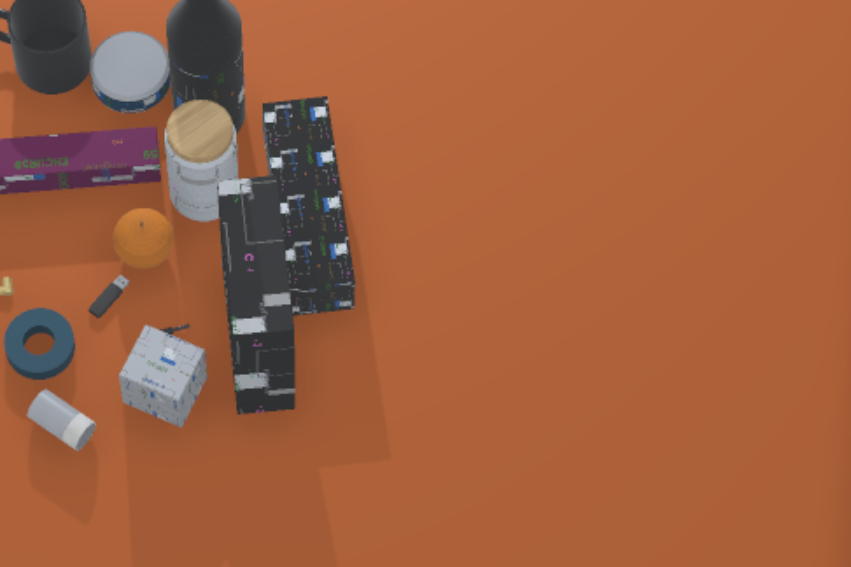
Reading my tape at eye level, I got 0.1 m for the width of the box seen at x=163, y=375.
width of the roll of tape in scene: 0.09 m
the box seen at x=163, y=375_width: 0.1 m
